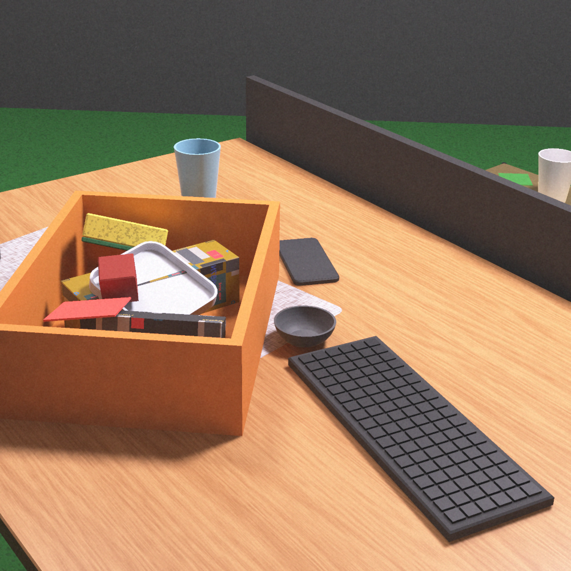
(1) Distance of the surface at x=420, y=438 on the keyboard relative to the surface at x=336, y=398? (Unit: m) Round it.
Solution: around 0.12 m
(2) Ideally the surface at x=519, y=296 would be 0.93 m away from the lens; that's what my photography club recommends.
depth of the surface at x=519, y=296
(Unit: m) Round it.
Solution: around 1.44 m
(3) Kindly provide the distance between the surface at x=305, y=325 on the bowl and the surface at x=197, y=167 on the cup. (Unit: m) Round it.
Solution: around 0.42 m
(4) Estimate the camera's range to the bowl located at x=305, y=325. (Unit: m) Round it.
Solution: around 1.35 m
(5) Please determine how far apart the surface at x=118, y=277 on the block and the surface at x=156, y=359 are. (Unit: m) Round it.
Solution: around 0.17 m
